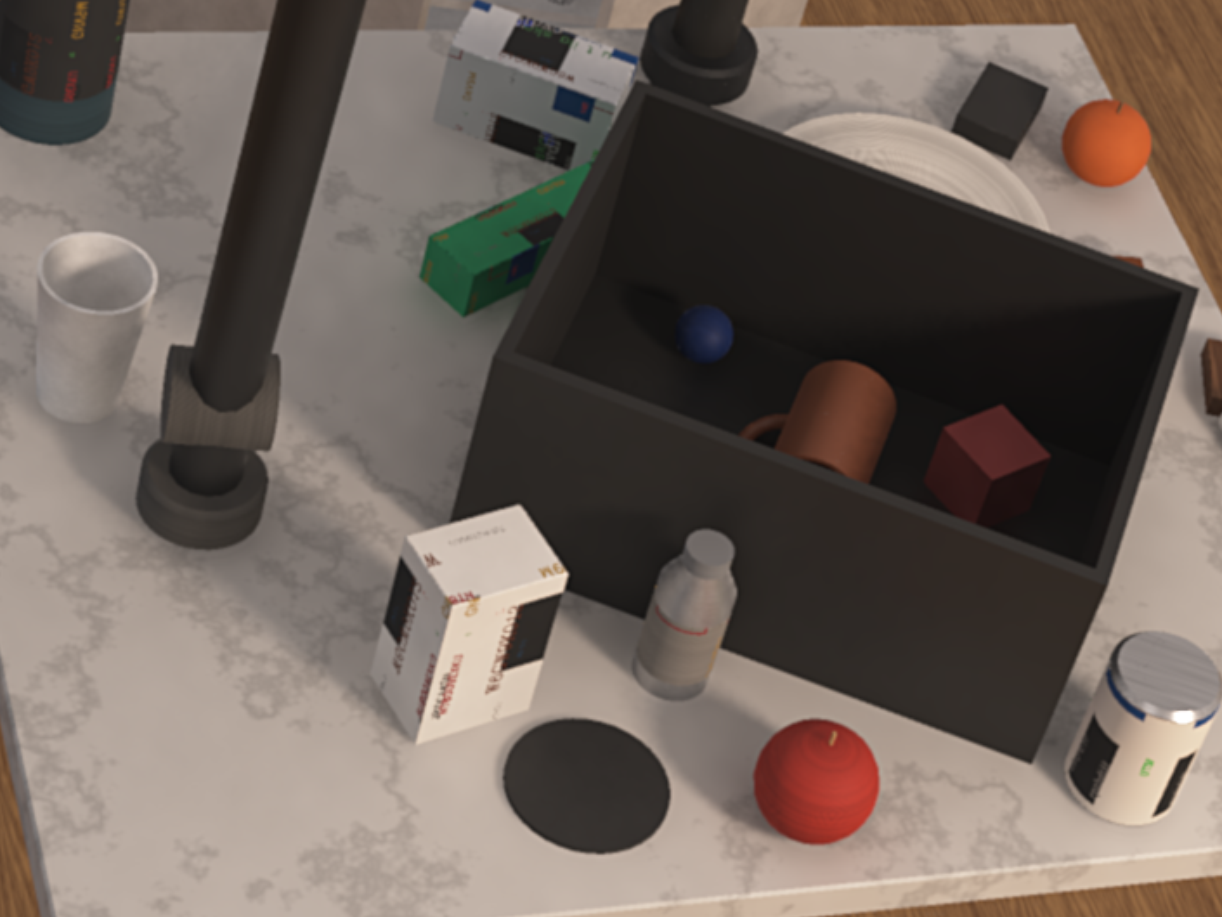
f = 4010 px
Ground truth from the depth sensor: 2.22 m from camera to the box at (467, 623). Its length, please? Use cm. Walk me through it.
Distance = 222.0 cm (given)
Opposite edges: (441, 735), (497, 511)
Apparent size = sqrt((497 - 441)**2 + (735 - 511)**2) = 231 px
Actual size = distance * apparent size / focal length = 222.0 * 231 / 4010 = 12.8 cm
